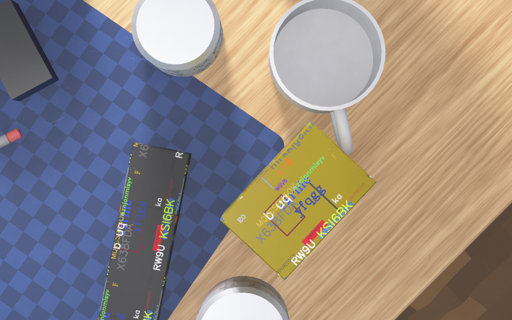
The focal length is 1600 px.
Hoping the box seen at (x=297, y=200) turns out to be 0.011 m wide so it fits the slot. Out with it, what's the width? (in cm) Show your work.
Distance ≈ 114.5 cm
Endpoints: (263, 168), (330, 231)
Apparent span = √((330 - 263)² + (231 - 168)²) = 92 px
Actual span = distance × apparent span / focal length = 114.5 × 92 / 1600 = 6.6 cm
